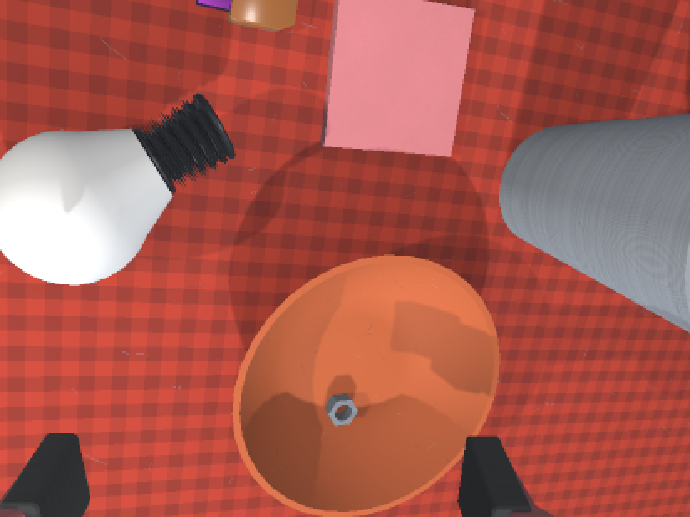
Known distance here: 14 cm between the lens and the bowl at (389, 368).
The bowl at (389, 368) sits 14 cm from the camera.
